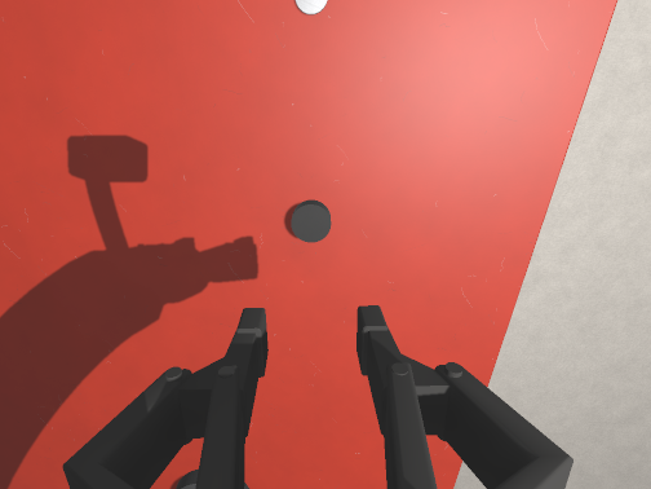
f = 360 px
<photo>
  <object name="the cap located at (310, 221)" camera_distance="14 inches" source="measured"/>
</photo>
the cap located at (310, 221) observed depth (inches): 14
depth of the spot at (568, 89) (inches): 13.1
